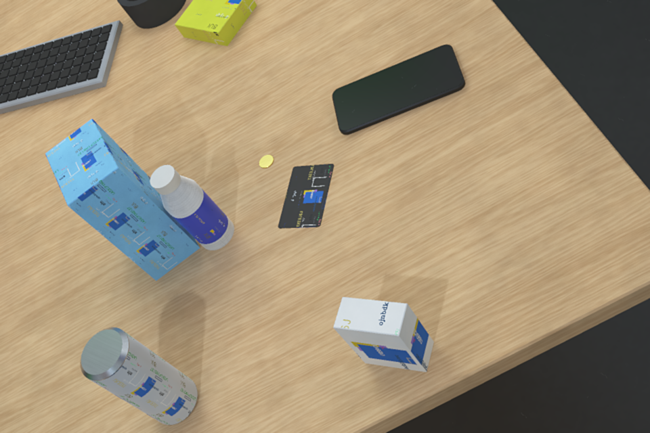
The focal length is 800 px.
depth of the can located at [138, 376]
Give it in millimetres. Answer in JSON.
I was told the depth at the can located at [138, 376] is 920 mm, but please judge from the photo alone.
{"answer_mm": 745}
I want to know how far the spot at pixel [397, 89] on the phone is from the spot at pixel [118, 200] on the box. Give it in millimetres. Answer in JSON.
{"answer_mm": 347}
